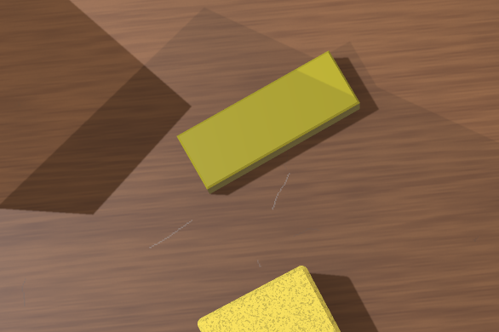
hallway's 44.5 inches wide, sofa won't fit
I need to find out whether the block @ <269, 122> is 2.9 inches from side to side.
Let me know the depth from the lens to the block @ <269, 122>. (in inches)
Approximately 25.8 inches.
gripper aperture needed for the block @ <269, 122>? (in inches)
Just about 1.2 inches.
